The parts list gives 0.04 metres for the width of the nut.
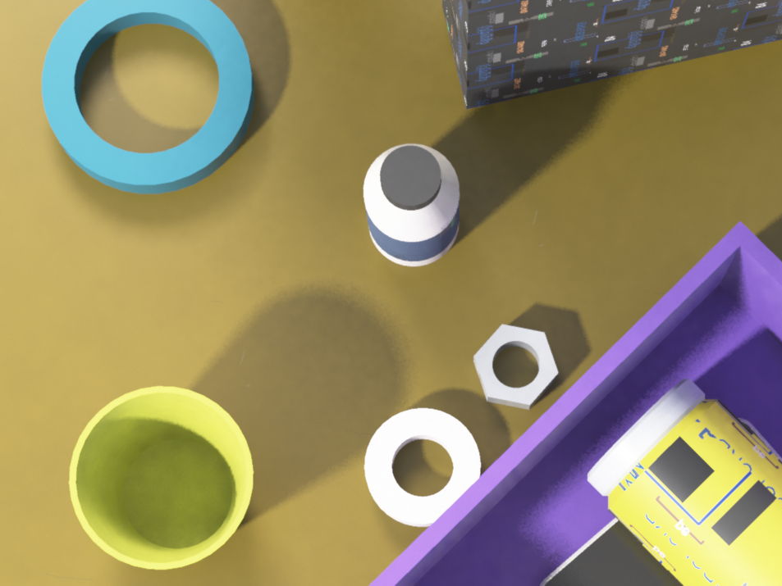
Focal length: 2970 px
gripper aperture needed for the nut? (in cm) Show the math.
Real size ≈ 4.0 cm (from the question)
Answer: 4.0 cm
